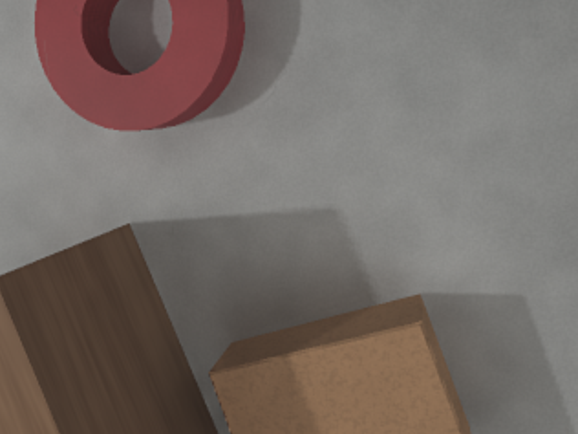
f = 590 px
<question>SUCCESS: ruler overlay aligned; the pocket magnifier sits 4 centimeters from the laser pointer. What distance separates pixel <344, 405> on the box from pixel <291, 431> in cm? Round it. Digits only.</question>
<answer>2</answer>
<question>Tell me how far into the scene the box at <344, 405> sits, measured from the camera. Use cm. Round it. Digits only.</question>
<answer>18</answer>
